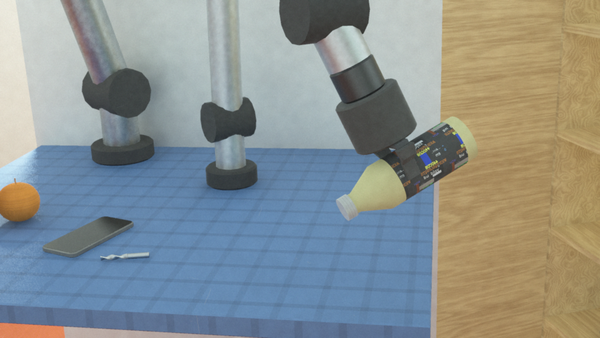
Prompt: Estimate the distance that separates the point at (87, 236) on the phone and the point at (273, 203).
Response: Approximately 321mm

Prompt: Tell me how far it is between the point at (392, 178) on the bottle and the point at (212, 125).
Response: Approximately 544mm

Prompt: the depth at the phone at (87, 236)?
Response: Approximately 1197mm

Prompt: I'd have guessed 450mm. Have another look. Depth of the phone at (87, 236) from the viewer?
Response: Approximately 1197mm

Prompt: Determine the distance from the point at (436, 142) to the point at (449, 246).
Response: Approximately 888mm

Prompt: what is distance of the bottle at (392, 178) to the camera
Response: Approximately 915mm

